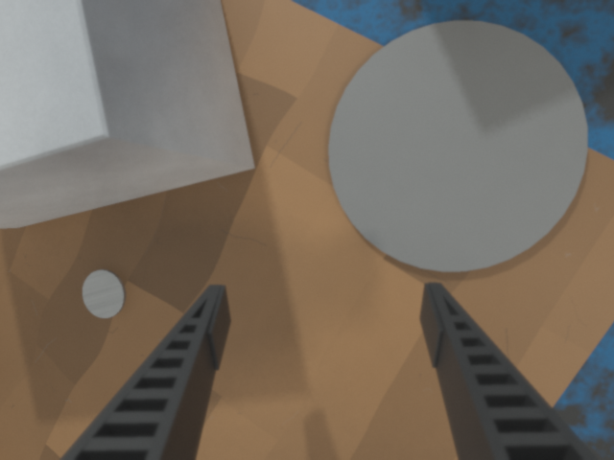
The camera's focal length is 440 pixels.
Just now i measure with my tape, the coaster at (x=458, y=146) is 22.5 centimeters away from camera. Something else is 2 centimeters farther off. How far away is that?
24.5 centimeters.
